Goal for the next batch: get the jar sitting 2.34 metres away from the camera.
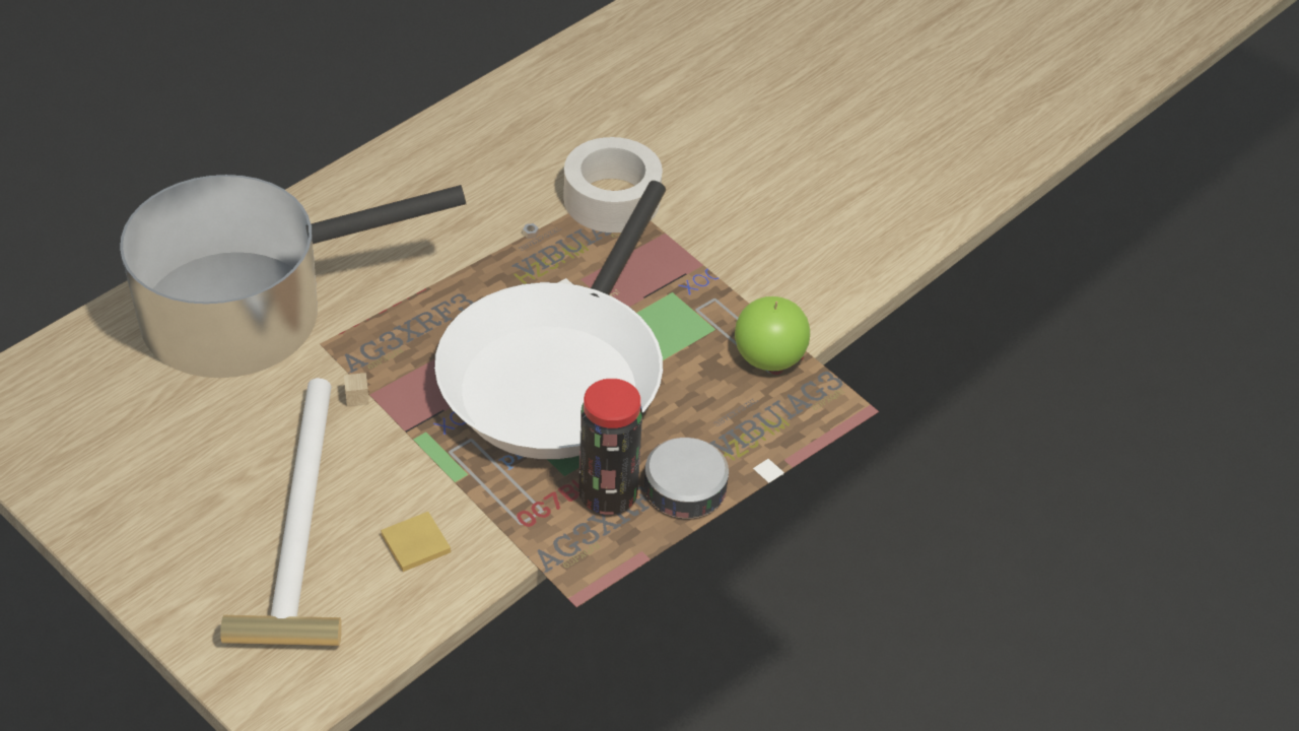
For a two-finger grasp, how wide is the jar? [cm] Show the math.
Distance ≈ 188.9 cm
Edges: (579, 445), (639, 447)
Size in the image = √((639 − 579)² + (447 − 445)²) = 60 px
Focal length ≈ 1930 px
Physical size = distance × size in the image ÷ focal length = 188.9 × 60 ÷ 1930 = 5.9 cm
